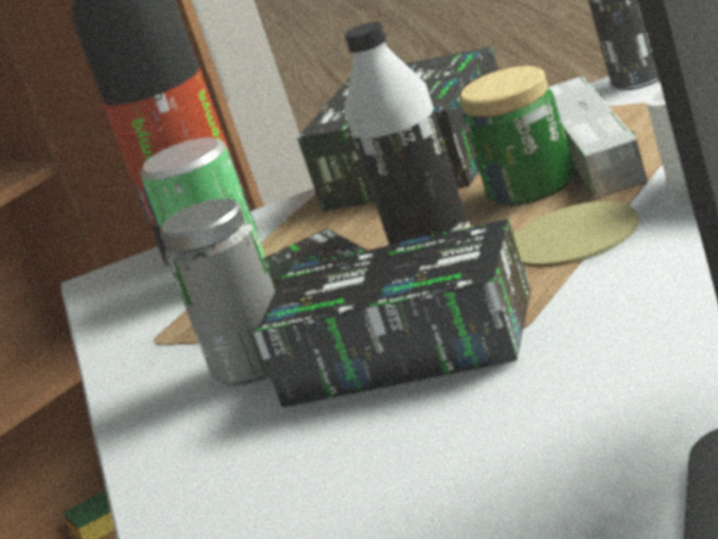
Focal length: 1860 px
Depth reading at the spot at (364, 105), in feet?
~4.6 ft
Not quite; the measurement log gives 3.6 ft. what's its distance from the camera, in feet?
3.6 ft
